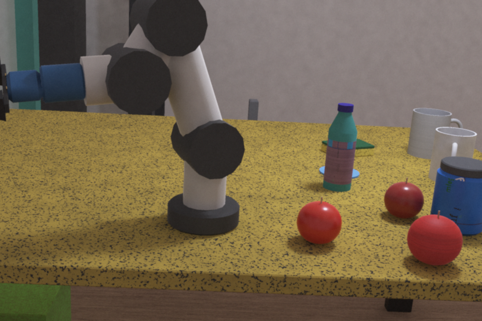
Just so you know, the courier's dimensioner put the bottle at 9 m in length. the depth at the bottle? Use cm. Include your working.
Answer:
9 m can't be right, so I'll go by the picture.
True span ≈ 17.3 cm
Endpoints: (336, 191), (346, 103)
Span in pixels = √((346 − 336)² + (191 − 103)²) = 89 px
Focal length ≈ 610 px
Depth = focal length × true span ÷ span in pixels = 610 × 17.3 ÷ 89 = 118.6 cm
